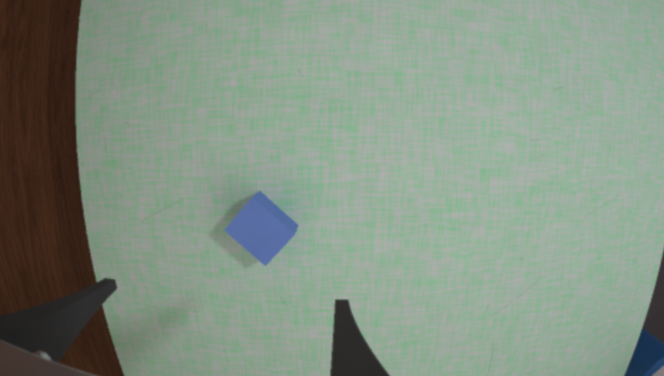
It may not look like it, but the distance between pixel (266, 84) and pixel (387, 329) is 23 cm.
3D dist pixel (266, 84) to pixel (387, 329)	23 cm
